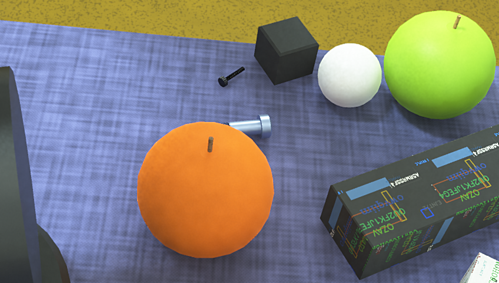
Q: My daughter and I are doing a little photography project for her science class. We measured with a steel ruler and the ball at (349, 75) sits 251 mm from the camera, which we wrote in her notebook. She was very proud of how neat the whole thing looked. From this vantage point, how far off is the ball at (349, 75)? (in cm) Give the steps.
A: Depth = 25.1 cm (given)
Answer: 25.1 cm
